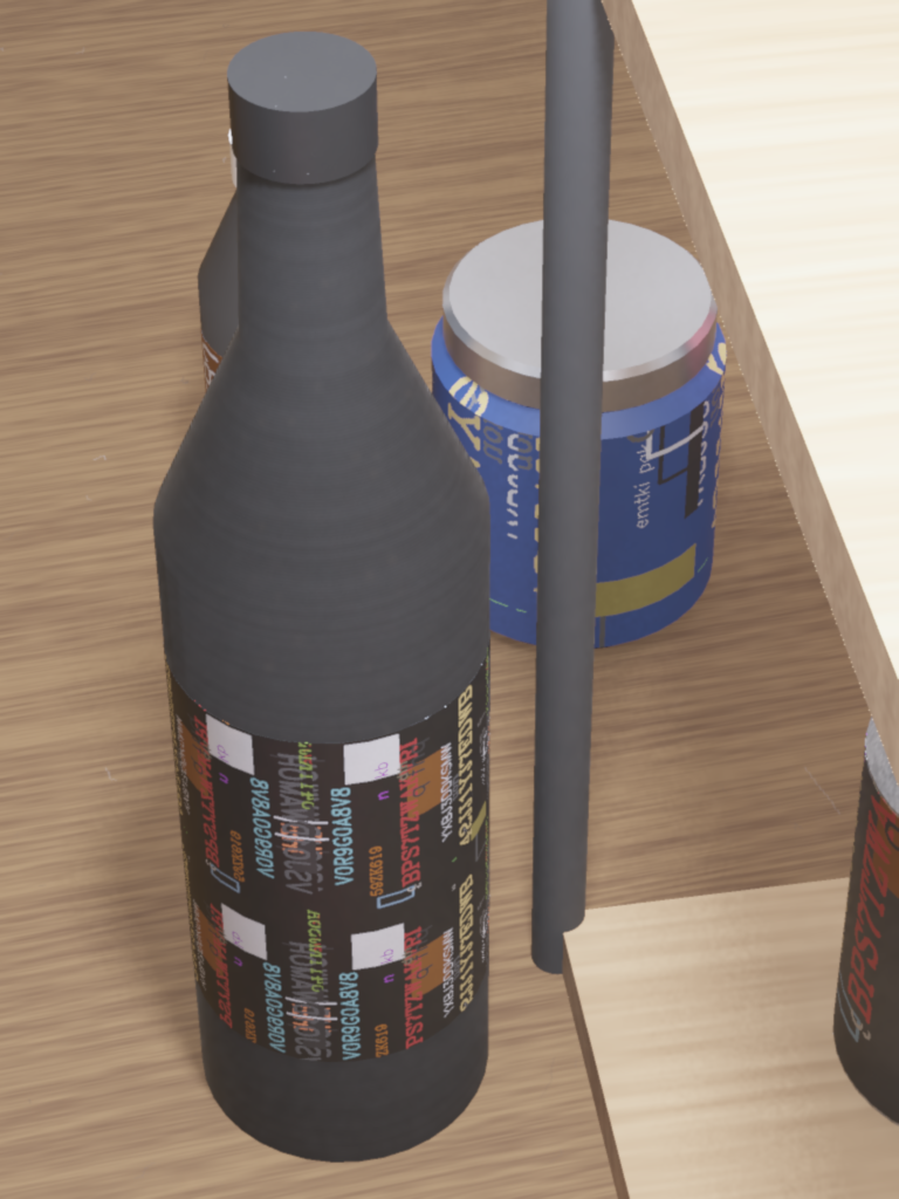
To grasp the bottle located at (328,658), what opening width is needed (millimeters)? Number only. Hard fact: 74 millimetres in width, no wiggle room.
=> 74
